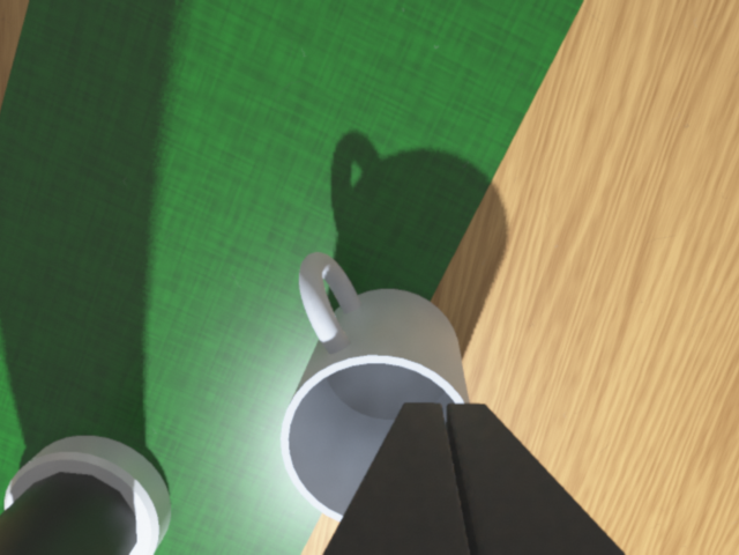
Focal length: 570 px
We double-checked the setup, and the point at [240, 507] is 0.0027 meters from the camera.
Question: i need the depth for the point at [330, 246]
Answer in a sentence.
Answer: It's roughly 0.298 meters from the lens.

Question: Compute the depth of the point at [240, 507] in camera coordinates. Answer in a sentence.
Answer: It looks closer to 0.345 meters, so I'd double-check that 0.0027 meters.

